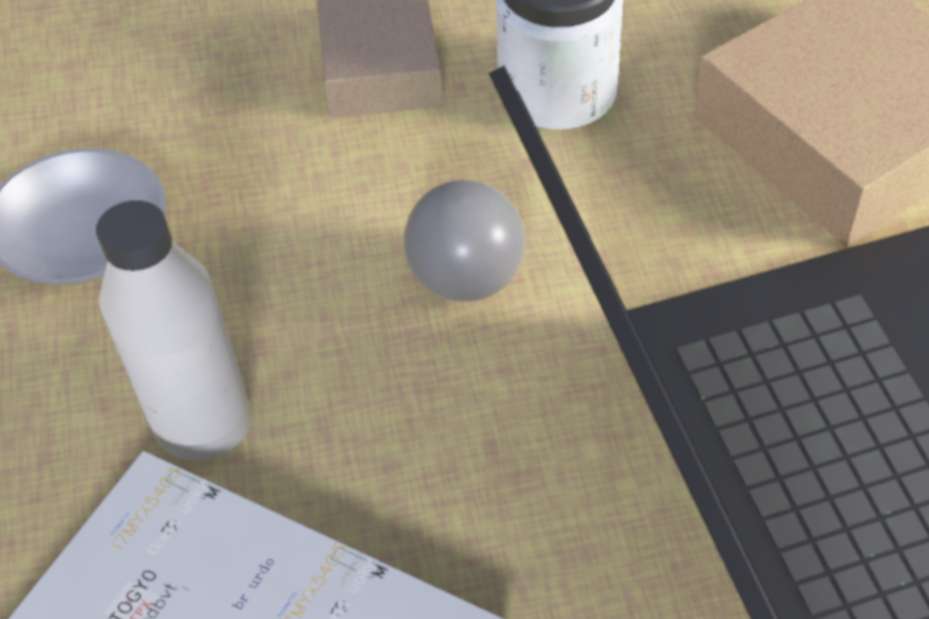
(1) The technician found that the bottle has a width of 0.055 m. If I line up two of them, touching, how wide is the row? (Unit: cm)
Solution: It works out to 11 centimeters.
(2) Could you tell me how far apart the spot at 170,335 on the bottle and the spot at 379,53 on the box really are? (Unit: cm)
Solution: 32.5 centimeters
